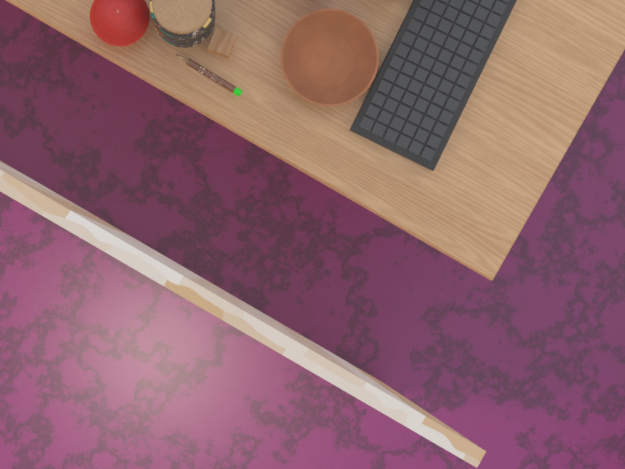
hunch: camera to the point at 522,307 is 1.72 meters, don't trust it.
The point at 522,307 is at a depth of 3.24 meters.
